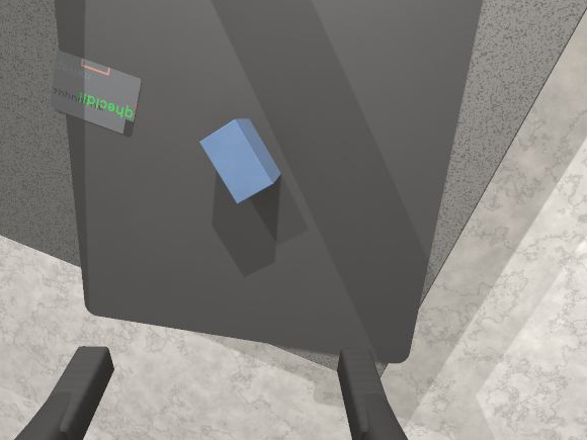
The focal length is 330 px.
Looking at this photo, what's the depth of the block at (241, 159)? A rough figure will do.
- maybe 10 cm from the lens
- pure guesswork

25 cm.

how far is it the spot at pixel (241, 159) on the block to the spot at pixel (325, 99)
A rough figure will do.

9 cm.

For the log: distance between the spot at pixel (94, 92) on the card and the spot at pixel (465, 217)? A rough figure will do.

35 cm.

